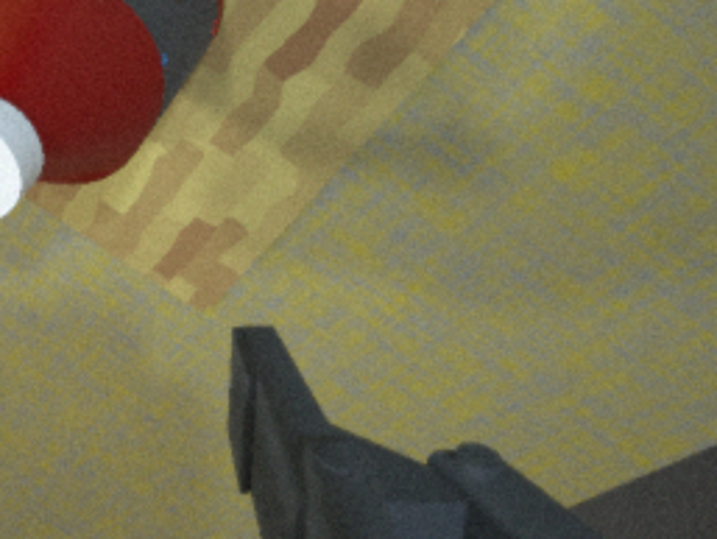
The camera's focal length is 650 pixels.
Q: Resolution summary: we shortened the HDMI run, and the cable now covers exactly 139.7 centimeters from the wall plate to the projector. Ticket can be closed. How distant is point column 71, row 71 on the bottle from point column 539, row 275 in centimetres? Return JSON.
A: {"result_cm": 26.5}
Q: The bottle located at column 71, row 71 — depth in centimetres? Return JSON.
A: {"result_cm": 15.7}
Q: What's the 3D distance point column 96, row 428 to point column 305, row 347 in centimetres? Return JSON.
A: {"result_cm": 18.3}
